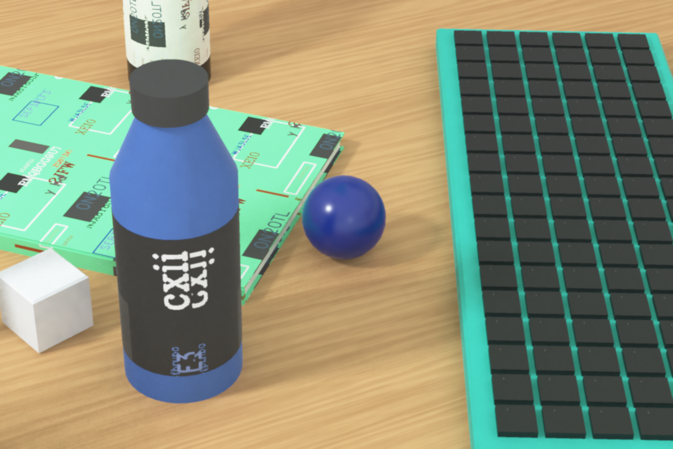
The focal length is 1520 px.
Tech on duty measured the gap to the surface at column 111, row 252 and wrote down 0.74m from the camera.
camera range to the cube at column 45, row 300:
0.679m
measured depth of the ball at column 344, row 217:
0.728m
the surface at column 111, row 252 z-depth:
0.74m
